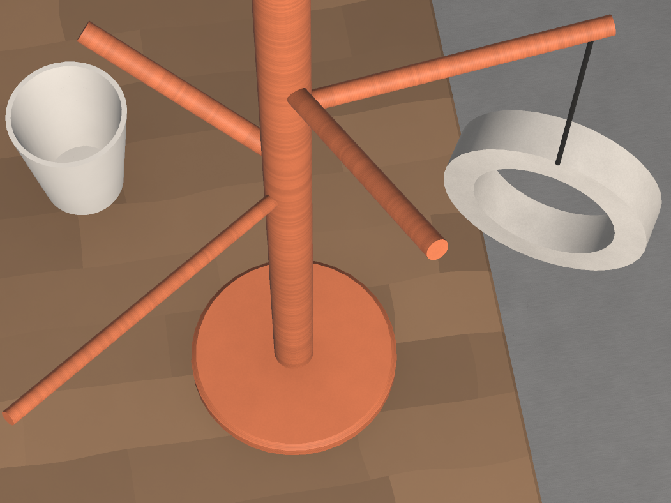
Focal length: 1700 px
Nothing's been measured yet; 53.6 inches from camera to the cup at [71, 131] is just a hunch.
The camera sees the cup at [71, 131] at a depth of 40 inches.
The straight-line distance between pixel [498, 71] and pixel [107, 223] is 41.5 inches.
